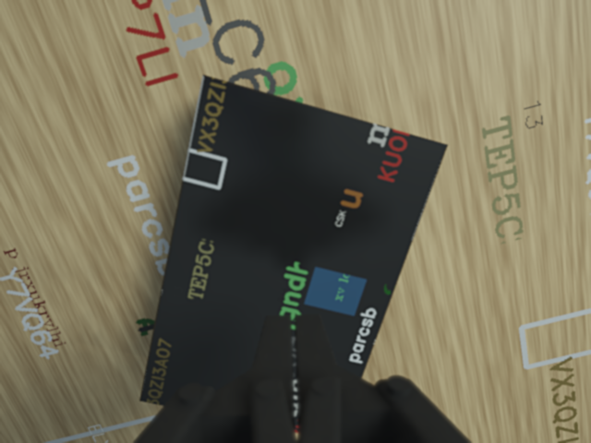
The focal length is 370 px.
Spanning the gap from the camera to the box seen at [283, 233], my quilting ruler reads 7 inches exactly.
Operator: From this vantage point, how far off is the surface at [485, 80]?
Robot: 7.9 inches
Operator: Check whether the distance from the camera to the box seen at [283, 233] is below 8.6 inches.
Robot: yep
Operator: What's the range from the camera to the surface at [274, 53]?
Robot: 7.7 inches
